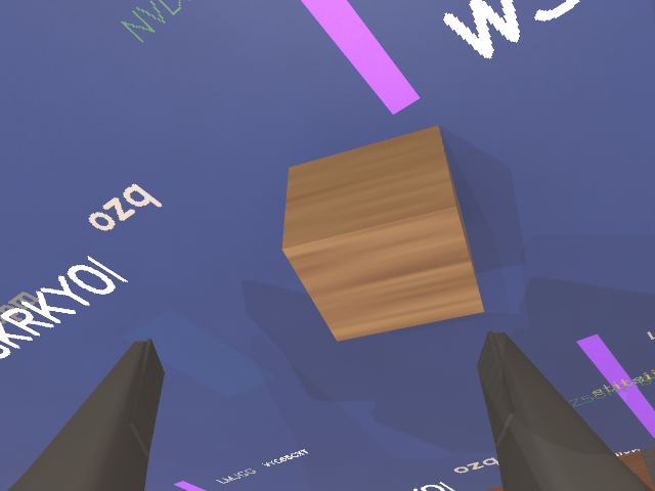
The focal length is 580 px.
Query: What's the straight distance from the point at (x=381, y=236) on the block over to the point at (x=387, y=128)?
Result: My estimate is 23 millimetres.
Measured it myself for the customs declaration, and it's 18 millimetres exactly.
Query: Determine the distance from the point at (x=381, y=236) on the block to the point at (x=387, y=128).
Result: I get 18 millimetres.
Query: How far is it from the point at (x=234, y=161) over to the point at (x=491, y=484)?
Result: Straight line: 138 millimetres.
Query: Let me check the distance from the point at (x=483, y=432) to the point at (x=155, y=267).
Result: Straight line: 96 millimetres.
